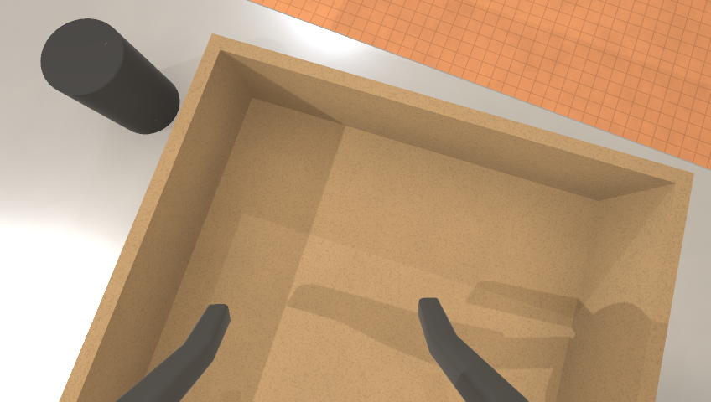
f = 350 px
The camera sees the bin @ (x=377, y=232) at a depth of 19.4 centimetres.
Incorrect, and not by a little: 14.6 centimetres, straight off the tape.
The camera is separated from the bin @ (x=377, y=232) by 14.6 centimetres.
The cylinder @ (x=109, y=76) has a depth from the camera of 11.8 centimetres.
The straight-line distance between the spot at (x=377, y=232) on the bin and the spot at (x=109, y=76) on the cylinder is 11.1 centimetres.
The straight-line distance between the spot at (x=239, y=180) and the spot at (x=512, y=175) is 11.7 centimetres.
